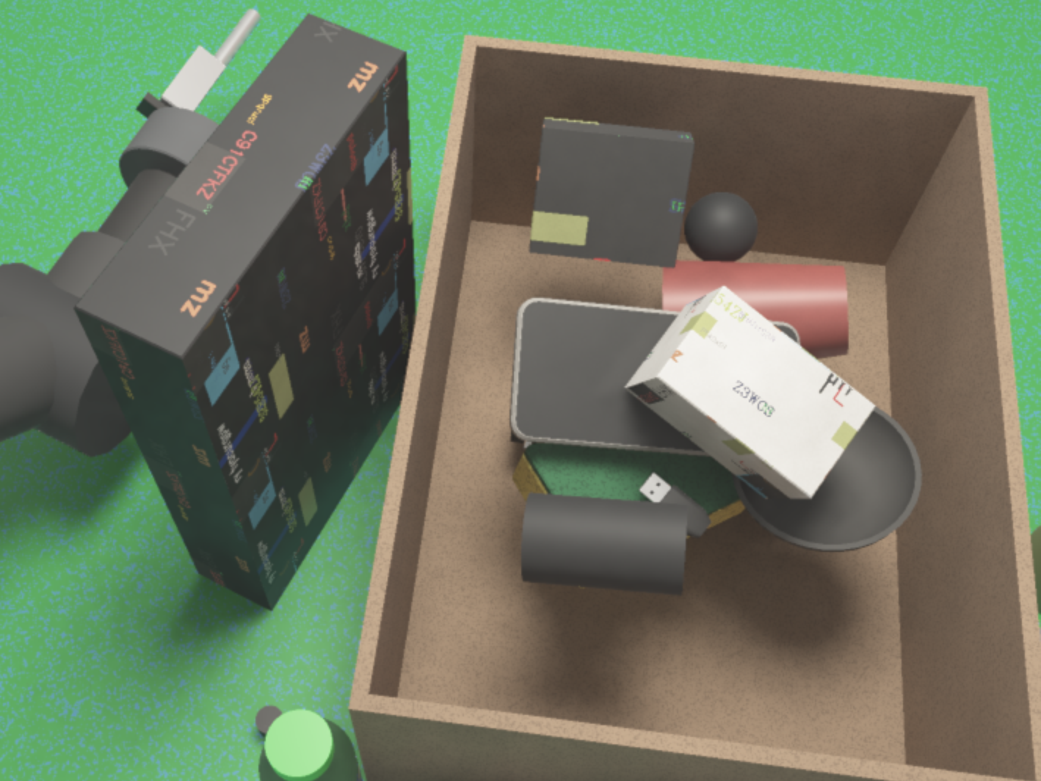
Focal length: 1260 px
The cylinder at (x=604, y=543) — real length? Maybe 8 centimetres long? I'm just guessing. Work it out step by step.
Distance from the camera ≈ 59.2 cm
Endpoints: (521, 537), (684, 550)
Size in the image = √((684 - 521)² + (550 - 537)²) = 164 px
True size = distance from the camera · size in the image / focal length = 59.2 · 164 / 1260 = 7.7 cm
